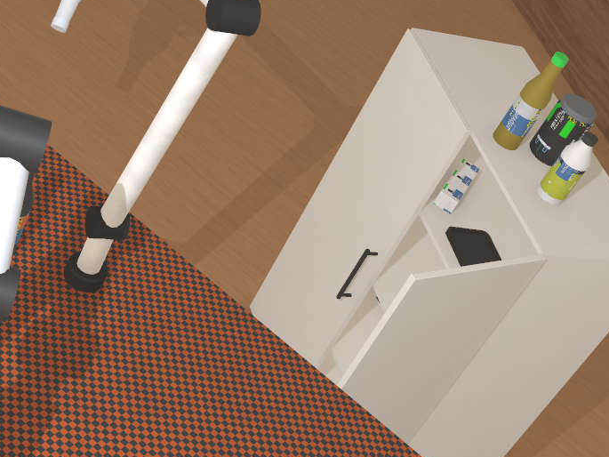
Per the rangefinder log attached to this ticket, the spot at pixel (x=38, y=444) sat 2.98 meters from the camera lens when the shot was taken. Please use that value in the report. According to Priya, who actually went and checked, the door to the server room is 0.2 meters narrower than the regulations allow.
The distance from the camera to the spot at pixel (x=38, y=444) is 2.98 meters.
